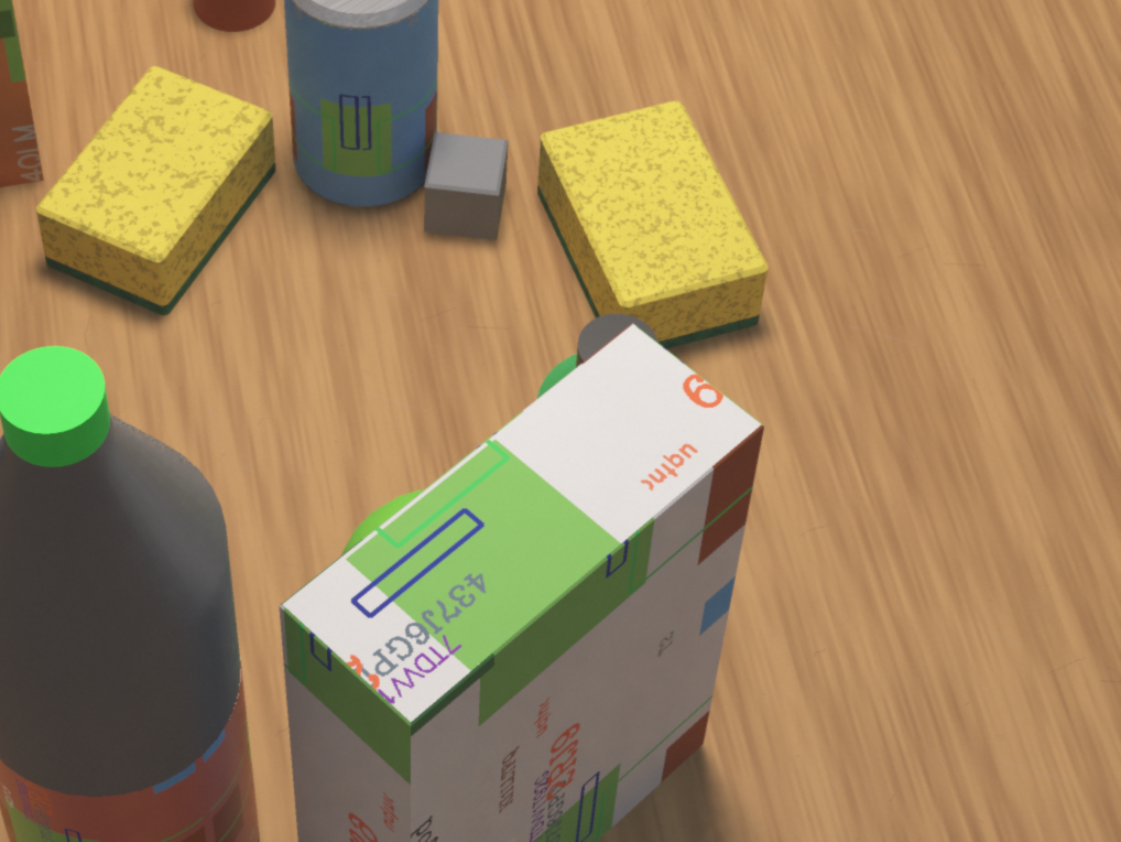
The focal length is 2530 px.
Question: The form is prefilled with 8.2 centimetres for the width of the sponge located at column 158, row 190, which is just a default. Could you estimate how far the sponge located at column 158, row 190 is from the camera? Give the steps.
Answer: Actual size ~ 7.2 cm
Edges: (93, 139), (225, 238)
Size in pixels = sqrt((225 - 93)**2 + (238 - 139)**2) = 165 px
Depth = focal length * actual size / size in pixels = 2530 * 7.2 / 165 = 110.4 cm
